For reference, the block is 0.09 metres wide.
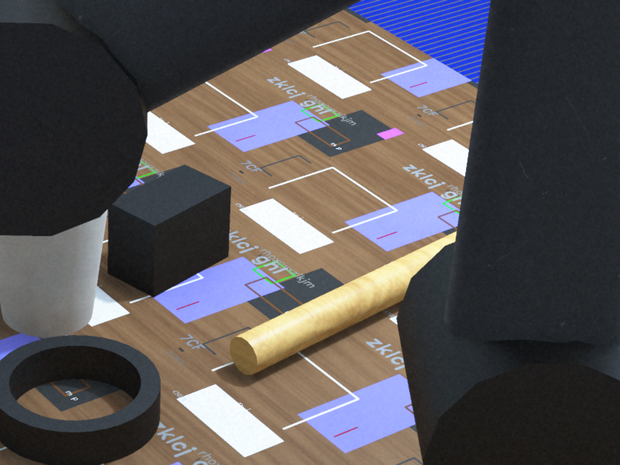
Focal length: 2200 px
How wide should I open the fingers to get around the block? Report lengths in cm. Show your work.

True size = 9.0 cm (your figure)
Answer: 9.0 cm
